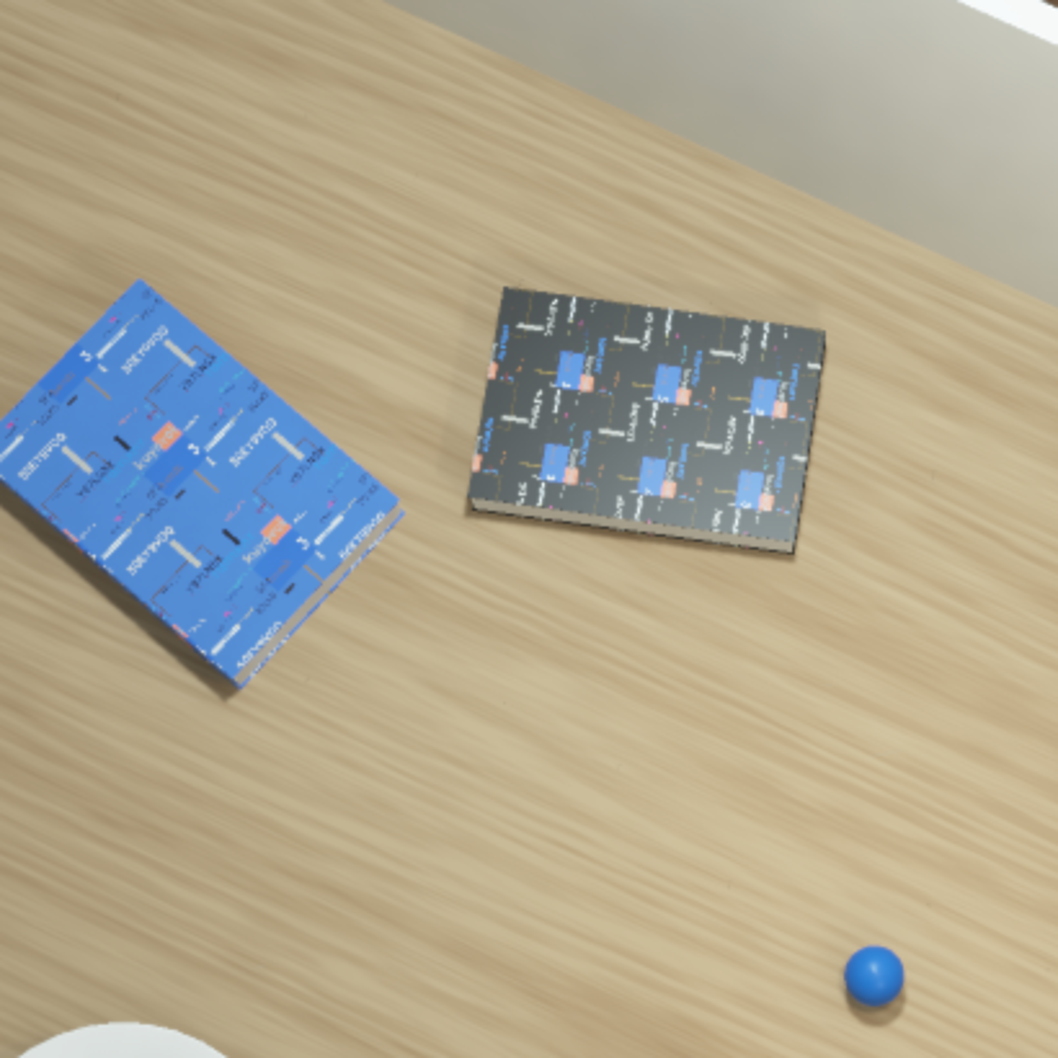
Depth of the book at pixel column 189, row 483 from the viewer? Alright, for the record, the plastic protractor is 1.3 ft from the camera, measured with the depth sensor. 7.2 ft
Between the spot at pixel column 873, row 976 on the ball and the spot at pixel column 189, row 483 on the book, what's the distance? 1.9 ft
